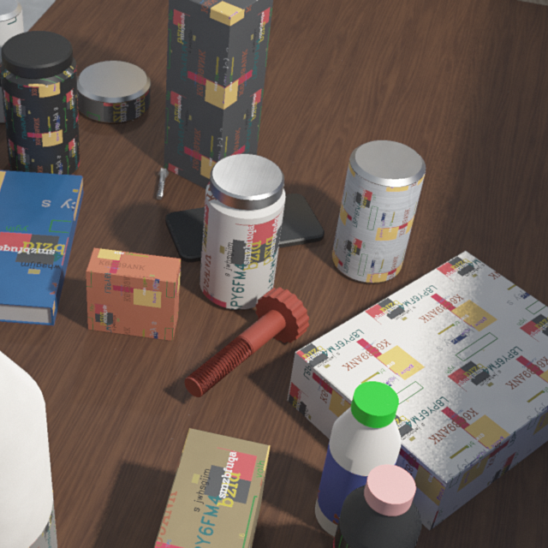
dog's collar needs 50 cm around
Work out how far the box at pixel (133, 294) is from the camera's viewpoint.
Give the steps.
Physical size ≈ 7.9 cm
Edge pixels: (87, 288), (178, 300)
Size in pixels = √((178 − 87)² + (300 − 288)²) = 92 px
Focal length ≈ 1010 px
Distance from the camera = focal length × physical size / size in pixels = 1010 × 7.9 / 92 = 86.7 cm
